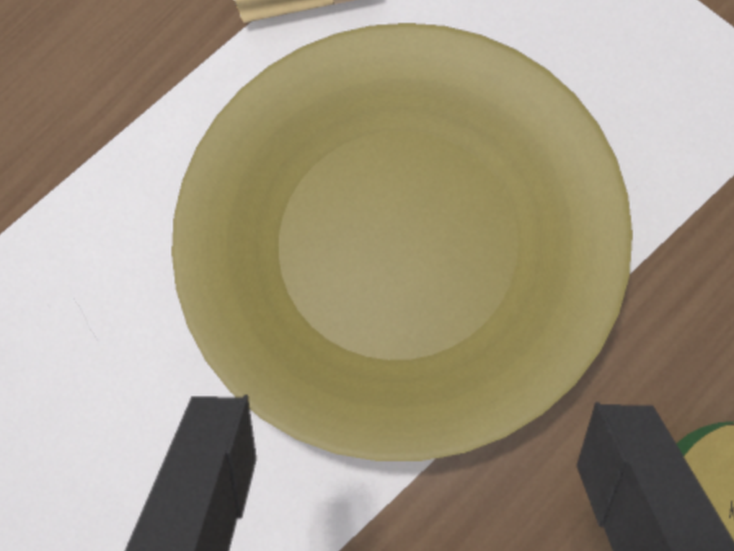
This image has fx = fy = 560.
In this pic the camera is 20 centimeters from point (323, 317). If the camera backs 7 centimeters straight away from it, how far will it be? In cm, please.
27 centimeters.
